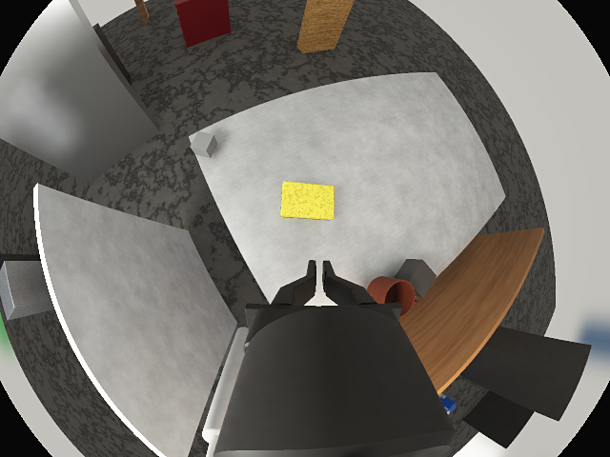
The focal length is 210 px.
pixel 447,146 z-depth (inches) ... 22
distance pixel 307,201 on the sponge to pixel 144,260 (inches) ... 22
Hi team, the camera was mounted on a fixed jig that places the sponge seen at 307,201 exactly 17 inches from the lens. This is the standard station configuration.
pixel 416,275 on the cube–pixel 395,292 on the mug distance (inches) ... 3
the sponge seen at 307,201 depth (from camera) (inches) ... 17
